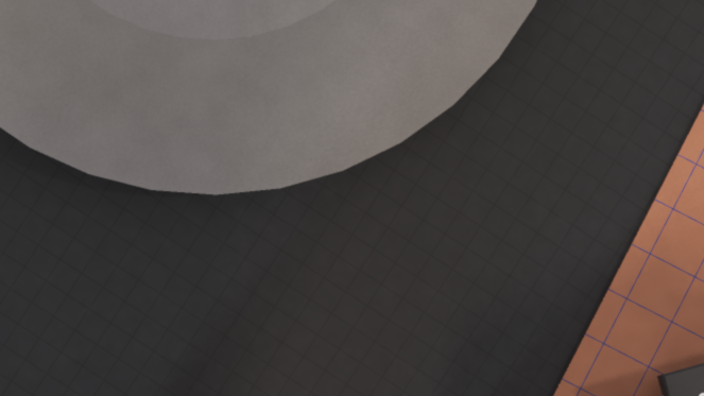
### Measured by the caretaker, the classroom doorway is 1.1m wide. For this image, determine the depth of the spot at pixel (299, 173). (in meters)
1.87m

